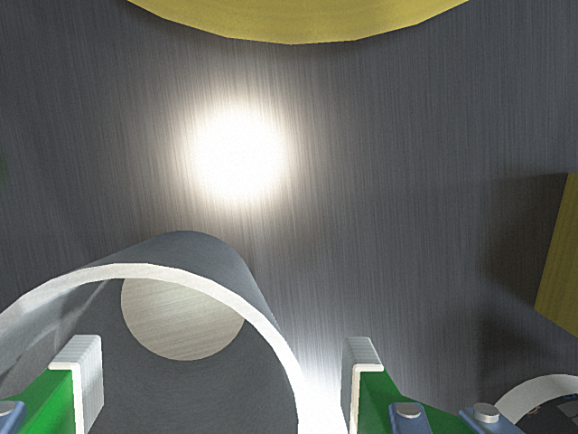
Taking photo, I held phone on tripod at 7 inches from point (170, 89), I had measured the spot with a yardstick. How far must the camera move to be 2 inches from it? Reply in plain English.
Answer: That would be 5 inches.
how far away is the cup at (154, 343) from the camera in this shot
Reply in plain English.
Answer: 7.5 inches from the camera.
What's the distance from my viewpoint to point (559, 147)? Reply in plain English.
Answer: That's 7.6 inches.
